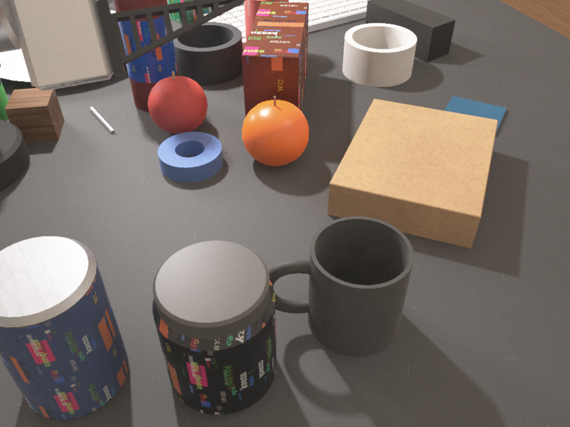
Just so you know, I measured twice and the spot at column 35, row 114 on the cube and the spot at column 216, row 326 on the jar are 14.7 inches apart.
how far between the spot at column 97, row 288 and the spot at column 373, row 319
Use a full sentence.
A straight line from the spot at column 97, row 288 to the spot at column 373, row 319 would be 6.4 inches long.

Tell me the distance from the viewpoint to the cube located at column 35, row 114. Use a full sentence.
Measured from the camera, the cube located at column 35, row 114 is 21.2 inches away.

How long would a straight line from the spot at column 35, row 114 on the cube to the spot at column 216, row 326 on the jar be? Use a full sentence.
In the real scene, the spot at column 35, row 114 on the cube and the spot at column 216, row 326 on the jar are separated by 14.7 inches, point to point.

